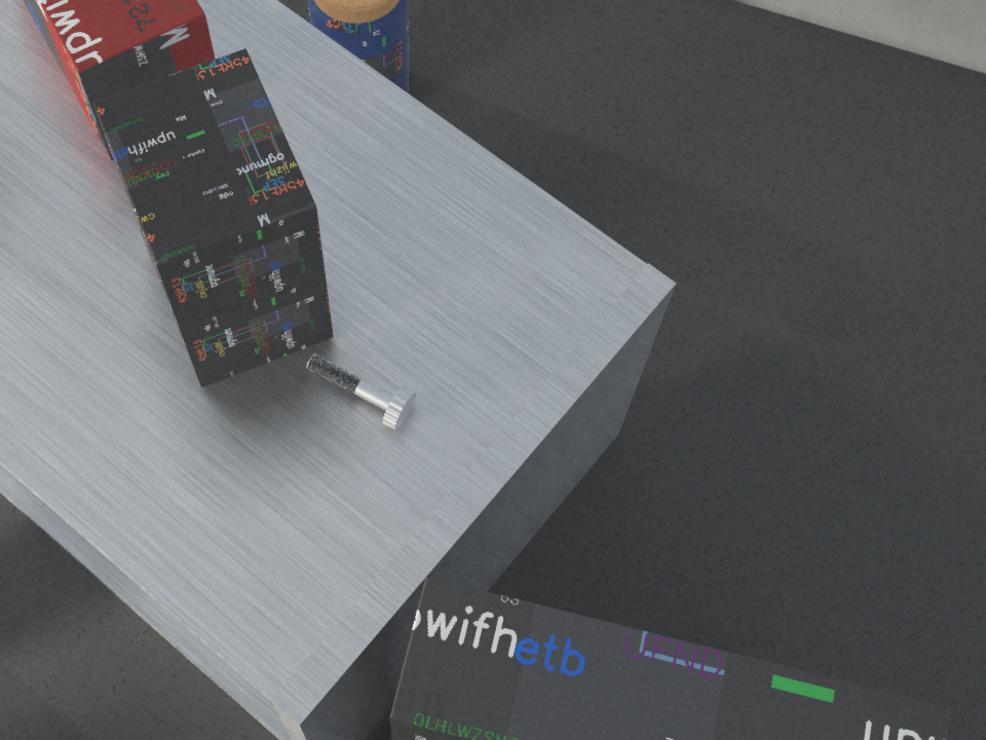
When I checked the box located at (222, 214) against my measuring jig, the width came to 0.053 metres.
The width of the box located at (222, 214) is 0.053 metres.
